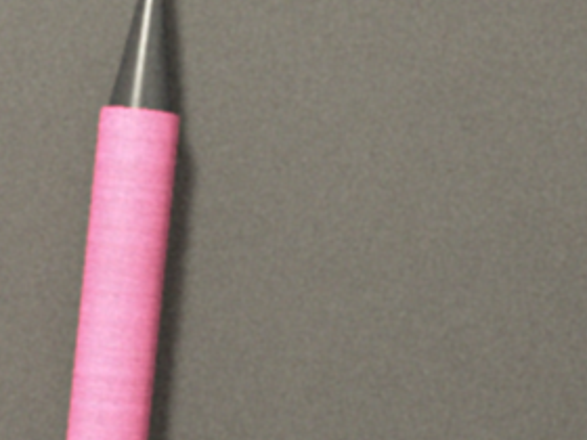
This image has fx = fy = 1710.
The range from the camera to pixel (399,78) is 14.8 in.
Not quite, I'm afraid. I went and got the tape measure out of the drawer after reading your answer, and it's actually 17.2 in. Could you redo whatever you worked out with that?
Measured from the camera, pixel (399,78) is 17.2 in away.
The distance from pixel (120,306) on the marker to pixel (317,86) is 3 in.
